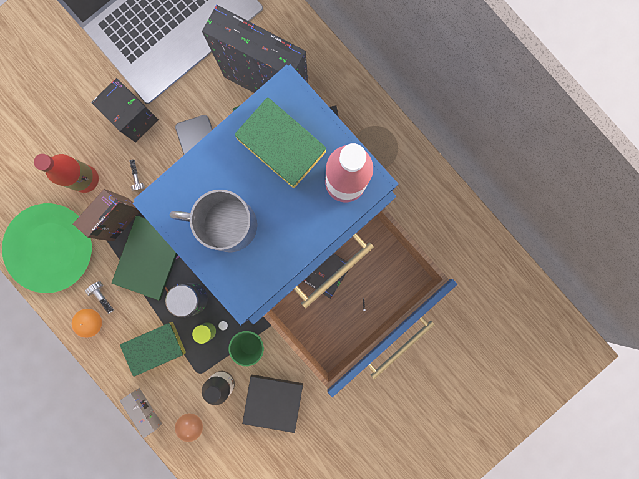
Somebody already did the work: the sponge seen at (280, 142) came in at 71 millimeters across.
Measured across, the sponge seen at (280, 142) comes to 71 millimeters.
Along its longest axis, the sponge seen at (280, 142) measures 109 millimeters.
